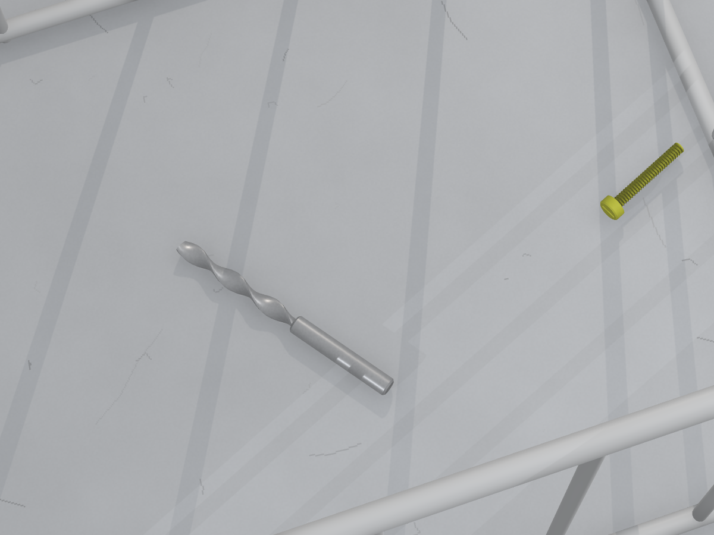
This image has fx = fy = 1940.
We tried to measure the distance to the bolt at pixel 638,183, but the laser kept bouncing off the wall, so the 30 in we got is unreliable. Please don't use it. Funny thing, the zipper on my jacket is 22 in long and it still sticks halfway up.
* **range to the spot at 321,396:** 23 in
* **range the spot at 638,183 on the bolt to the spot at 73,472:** 8 in
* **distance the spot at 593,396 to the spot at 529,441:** 1 in
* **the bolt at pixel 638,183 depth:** 24 in
